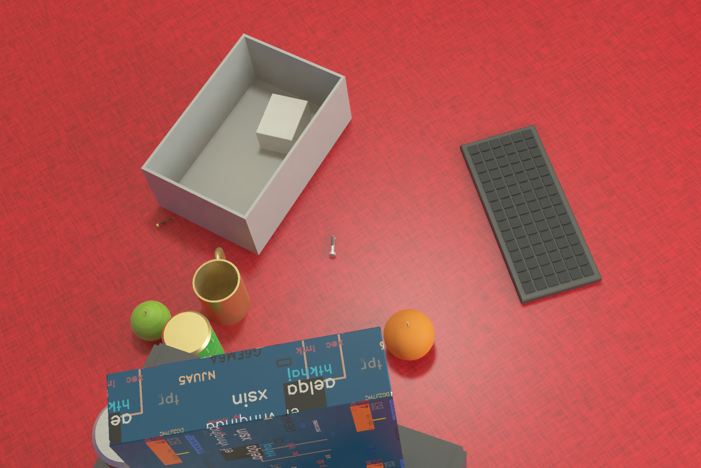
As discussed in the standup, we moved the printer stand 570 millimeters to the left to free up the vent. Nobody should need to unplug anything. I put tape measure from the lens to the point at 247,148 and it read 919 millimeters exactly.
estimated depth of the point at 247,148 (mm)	919
